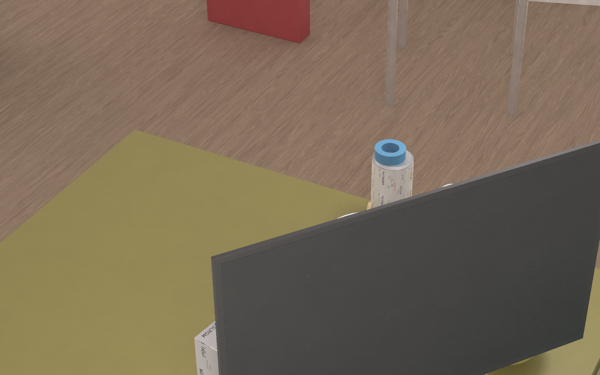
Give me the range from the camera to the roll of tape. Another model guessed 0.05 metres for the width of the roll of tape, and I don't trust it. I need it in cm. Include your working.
Real size ≈ 5.4 cm
Edge pixels: (374, 152), (405, 152)
Apparent size = 405 - 374 = 31 px
Focal length ≈ 1200 px
Depth = focal length · real size / apparent size = 1200 · 5.4 / 31 = 209.0 cm
